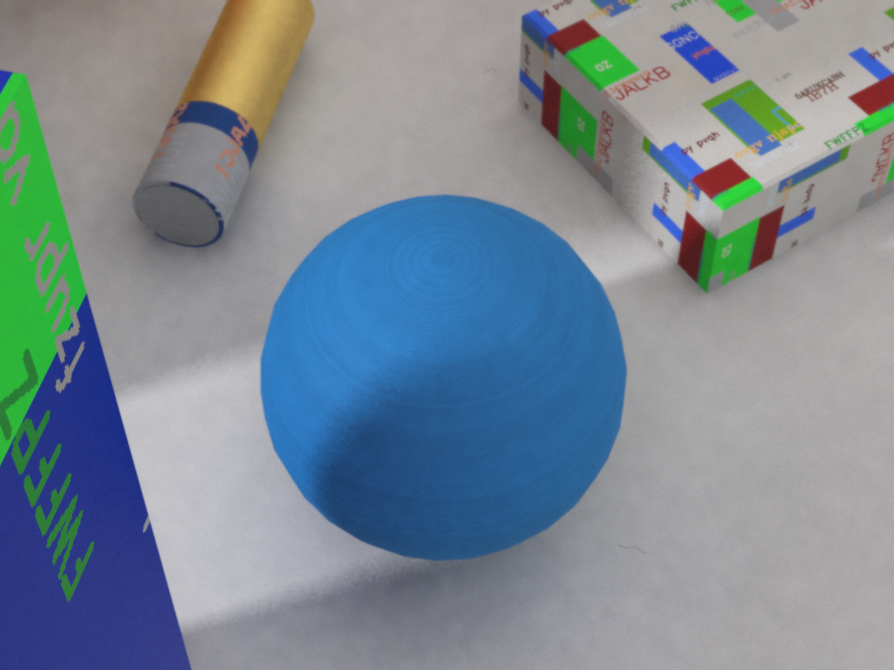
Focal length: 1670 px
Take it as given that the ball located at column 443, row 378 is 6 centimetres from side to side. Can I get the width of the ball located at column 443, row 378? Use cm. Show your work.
Real size = 6.0 cm (as stated)
Answer: 6.0 cm
